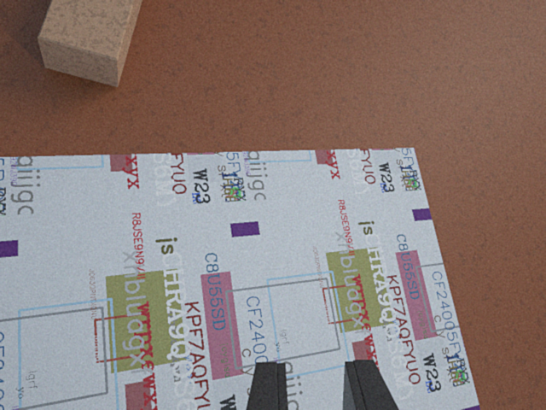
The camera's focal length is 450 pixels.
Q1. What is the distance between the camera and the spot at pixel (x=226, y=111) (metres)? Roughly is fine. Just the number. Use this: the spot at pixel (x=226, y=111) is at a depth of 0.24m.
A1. 0.24

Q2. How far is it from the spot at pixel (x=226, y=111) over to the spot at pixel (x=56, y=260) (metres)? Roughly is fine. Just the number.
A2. 0.11

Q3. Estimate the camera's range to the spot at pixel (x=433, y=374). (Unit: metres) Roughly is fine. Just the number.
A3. 0.23

